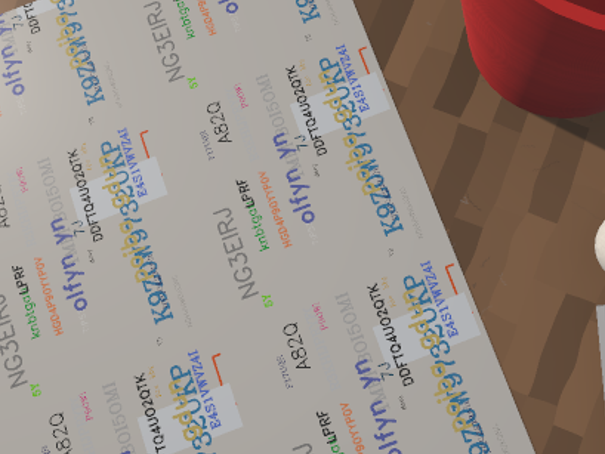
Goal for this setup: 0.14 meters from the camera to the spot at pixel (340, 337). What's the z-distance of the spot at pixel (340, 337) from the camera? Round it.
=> Approx. 0.17 meters
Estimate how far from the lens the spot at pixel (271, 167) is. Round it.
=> Approx. 0.19 meters
